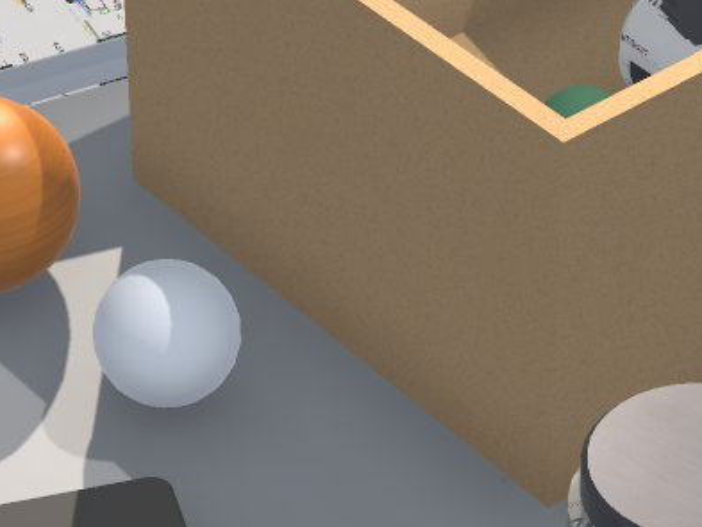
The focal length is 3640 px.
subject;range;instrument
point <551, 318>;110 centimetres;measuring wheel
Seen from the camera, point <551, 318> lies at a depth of 110 centimetres.
